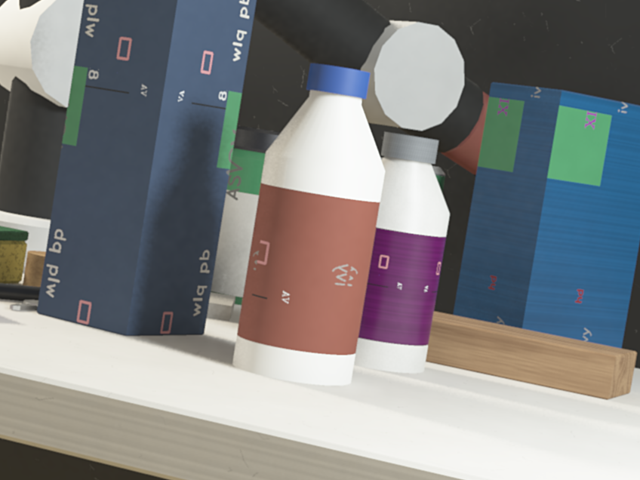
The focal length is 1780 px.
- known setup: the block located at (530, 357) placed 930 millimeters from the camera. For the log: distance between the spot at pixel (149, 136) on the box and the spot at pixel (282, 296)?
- Approx. 116 millimeters
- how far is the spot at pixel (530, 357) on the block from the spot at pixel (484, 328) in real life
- Approx. 31 millimeters
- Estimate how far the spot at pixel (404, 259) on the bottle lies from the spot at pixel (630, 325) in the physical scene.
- Approx. 567 millimeters
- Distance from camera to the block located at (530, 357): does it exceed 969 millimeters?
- No
